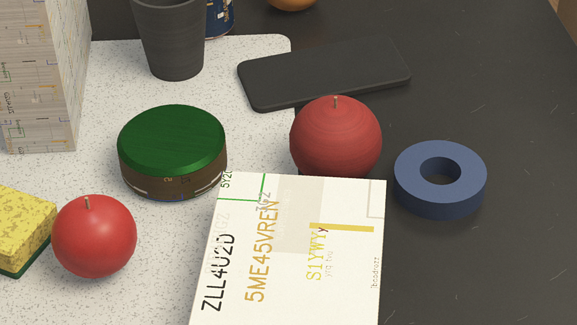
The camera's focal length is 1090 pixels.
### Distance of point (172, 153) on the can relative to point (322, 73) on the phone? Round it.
18 centimetres

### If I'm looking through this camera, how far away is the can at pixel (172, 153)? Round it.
83 centimetres

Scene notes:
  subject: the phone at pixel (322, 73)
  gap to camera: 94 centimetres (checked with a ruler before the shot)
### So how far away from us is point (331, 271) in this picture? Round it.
72 centimetres

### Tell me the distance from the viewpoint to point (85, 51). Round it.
96 centimetres

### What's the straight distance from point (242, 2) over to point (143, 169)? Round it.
28 centimetres

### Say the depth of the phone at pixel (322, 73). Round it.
94 centimetres

